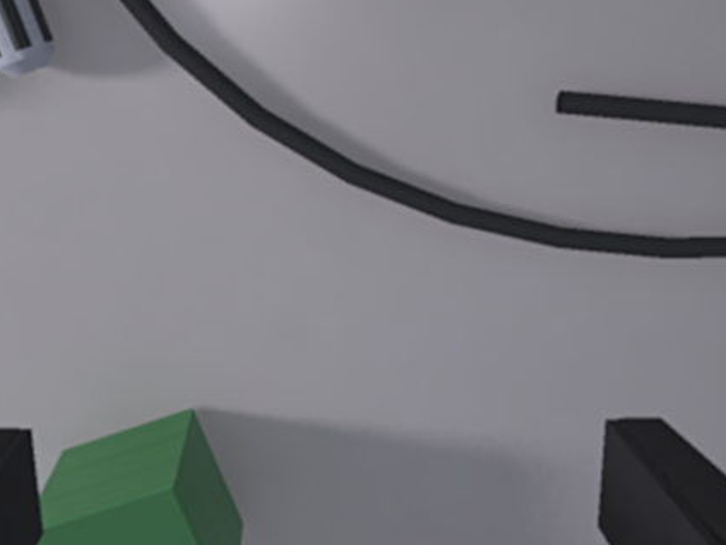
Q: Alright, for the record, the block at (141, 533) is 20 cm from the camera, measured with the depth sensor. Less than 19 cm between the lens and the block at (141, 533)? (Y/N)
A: N
